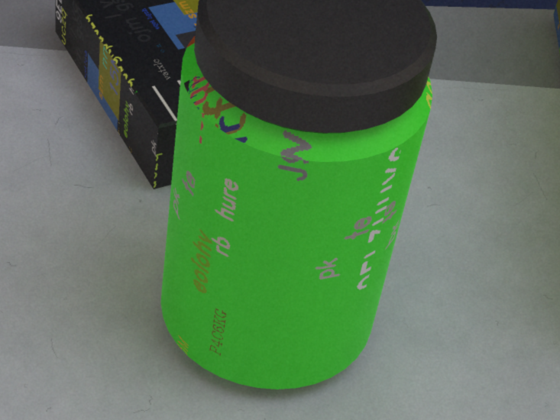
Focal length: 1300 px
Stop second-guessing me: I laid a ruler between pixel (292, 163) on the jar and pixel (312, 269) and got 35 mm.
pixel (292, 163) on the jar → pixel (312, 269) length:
35 mm.
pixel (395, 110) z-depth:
291 mm.
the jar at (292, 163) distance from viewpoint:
290 mm.
